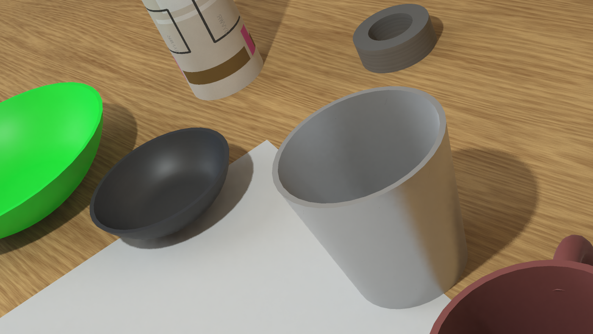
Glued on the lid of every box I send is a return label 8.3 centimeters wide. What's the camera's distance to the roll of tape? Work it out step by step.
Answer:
True span ≈ 5.3 cm
Edge pixels: (357, 53), (432, 23)
Apparent span = √((432 - 357)² + (53 - 23)²) = 81 px
Focal length ≈ 920 px
Distance from the camera = focal length · true span / apparent span = 920 · 5.3 / 81 = 60.2 cm
